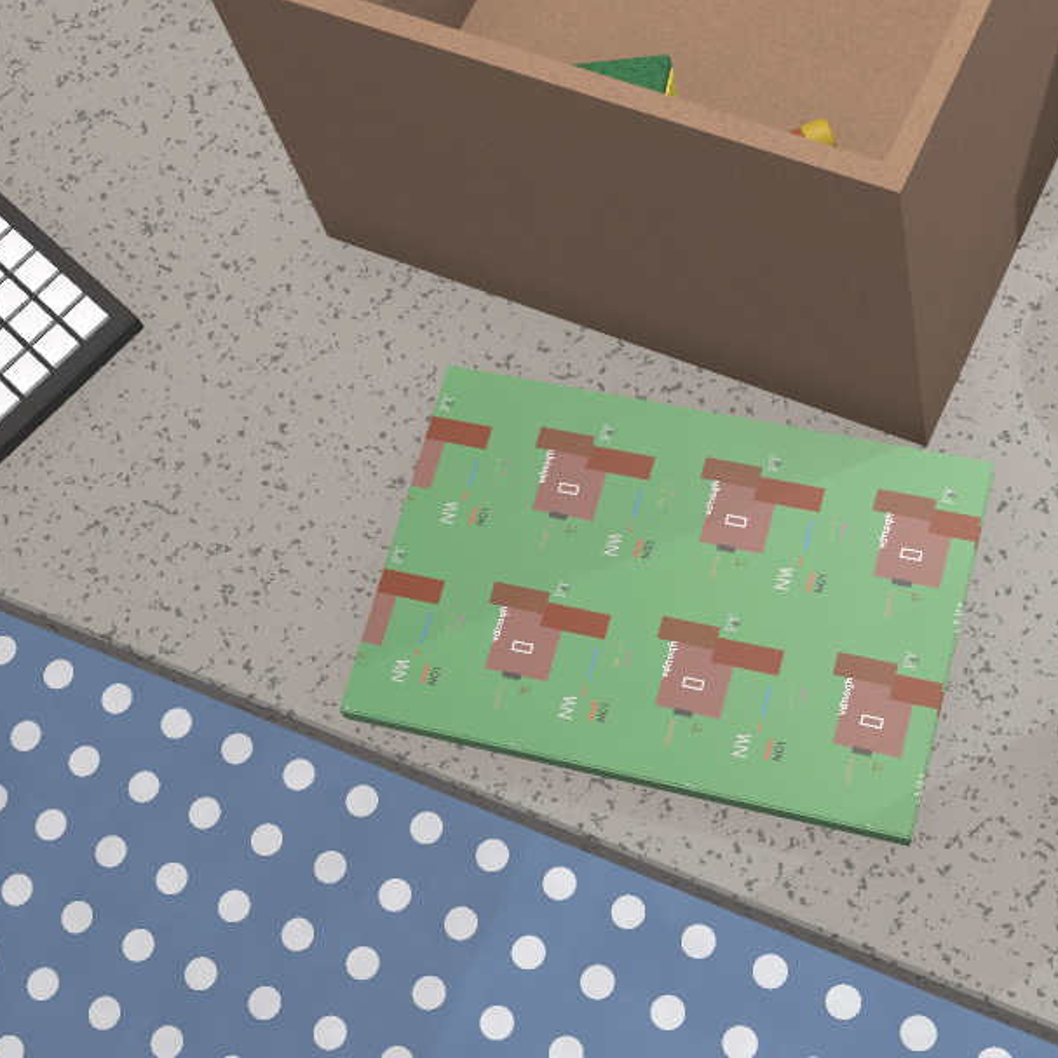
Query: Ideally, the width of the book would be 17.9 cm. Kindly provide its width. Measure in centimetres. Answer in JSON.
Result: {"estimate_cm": 16.9}
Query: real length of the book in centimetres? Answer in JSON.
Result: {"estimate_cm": 24.5}
